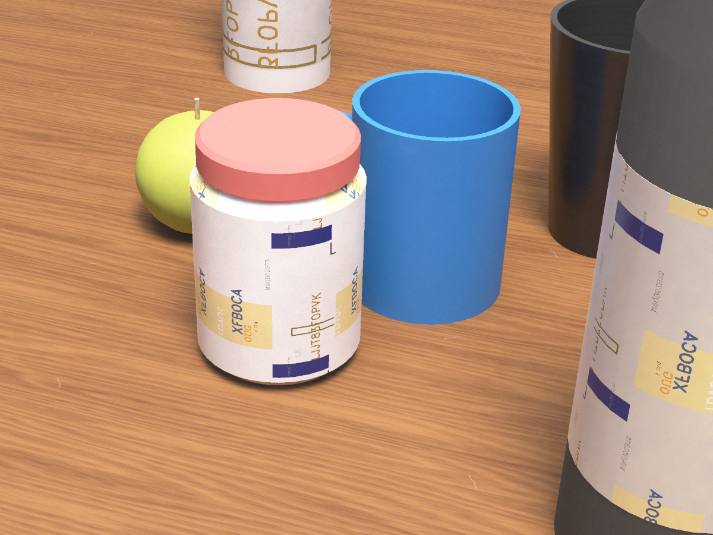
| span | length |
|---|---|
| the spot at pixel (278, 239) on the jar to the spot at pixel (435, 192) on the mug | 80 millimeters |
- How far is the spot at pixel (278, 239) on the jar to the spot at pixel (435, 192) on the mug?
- Straight line: 80 millimeters.
